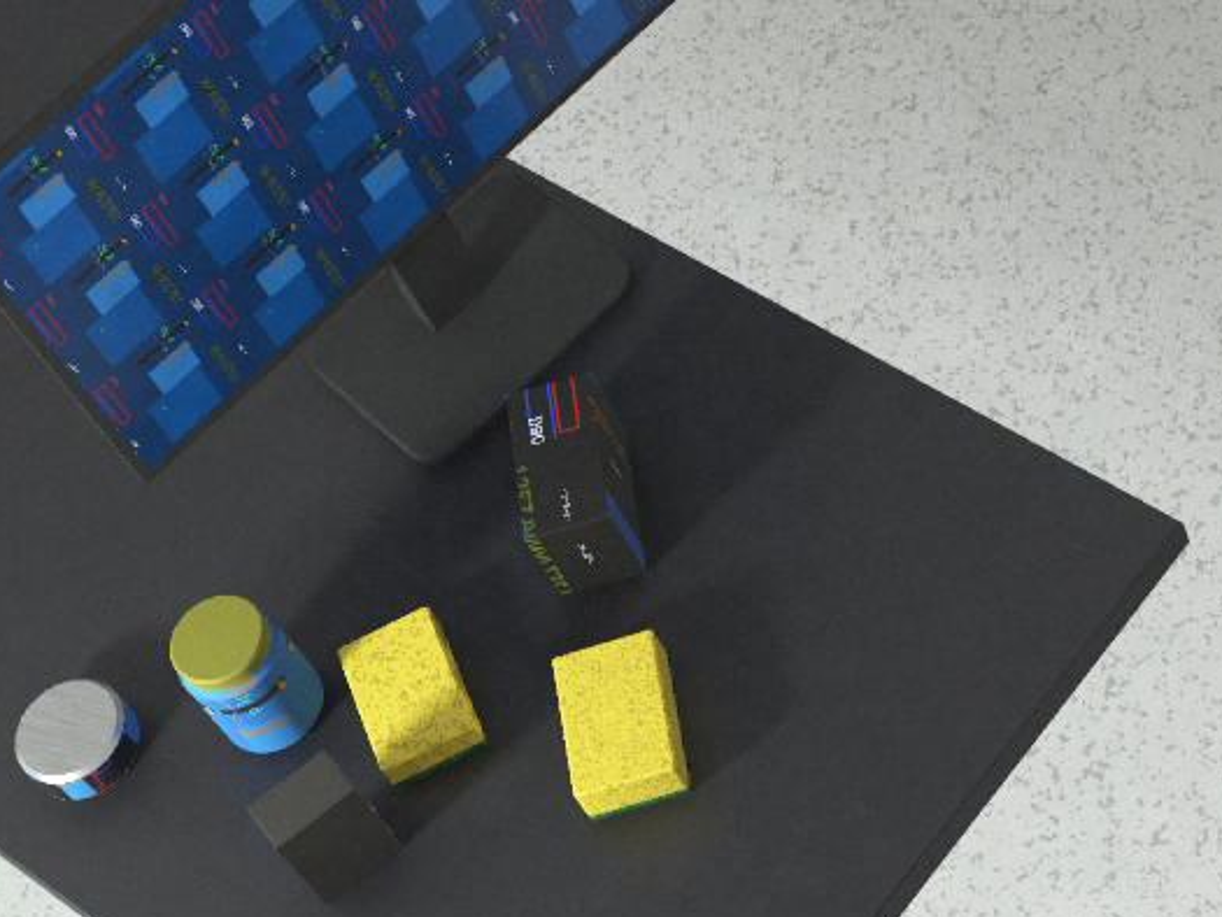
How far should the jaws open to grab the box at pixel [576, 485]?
0.08 meters.
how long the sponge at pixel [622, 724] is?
0.12 meters.
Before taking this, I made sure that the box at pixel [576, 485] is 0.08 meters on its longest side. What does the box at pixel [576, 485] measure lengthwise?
0.08 meters.
